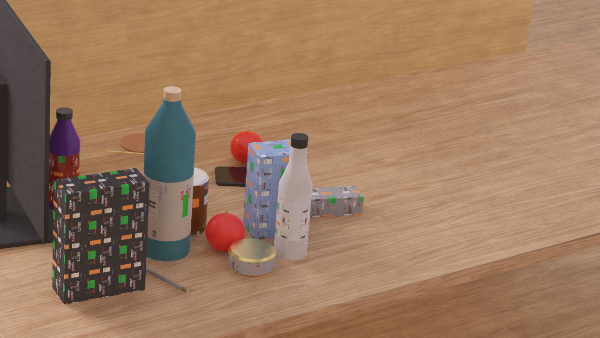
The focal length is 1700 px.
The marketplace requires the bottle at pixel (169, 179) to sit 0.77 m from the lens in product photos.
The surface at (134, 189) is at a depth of 2.81 m.
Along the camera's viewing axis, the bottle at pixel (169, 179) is 2.94 m out.
